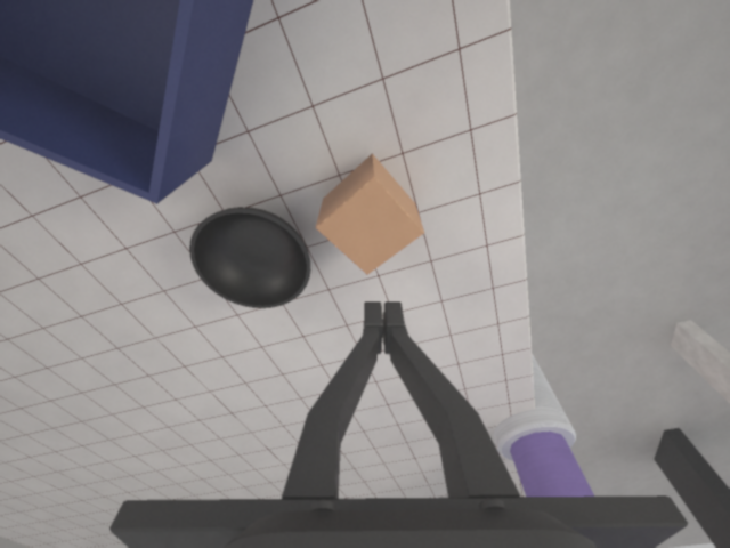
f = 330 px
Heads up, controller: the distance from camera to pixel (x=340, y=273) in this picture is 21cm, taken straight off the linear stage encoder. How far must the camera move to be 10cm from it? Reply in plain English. That comes to 11cm.
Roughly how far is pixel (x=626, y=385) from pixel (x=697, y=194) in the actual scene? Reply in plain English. It comes to 77.3cm.
